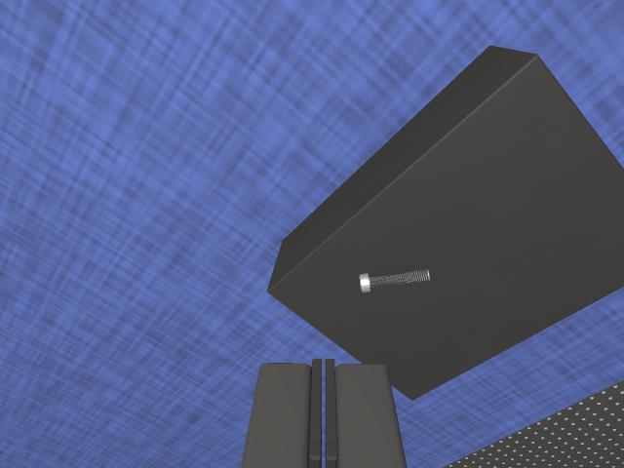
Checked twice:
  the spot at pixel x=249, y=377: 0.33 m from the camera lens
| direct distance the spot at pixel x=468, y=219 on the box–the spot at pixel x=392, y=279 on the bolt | 0.046 m |
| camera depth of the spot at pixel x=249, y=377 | 0.33 m |
